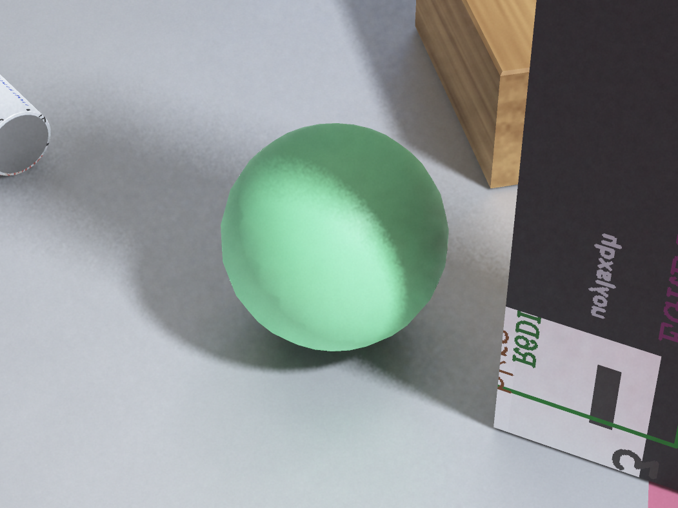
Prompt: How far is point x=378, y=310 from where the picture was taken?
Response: approximately 435 millimetres

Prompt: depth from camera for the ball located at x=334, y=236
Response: approximately 426 millimetres

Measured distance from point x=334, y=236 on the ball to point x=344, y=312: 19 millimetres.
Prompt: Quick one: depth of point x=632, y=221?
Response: approximately 376 millimetres

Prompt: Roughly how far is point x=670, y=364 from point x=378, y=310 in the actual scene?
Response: approximately 70 millimetres

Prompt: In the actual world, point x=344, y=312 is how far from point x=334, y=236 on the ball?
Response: 19 millimetres

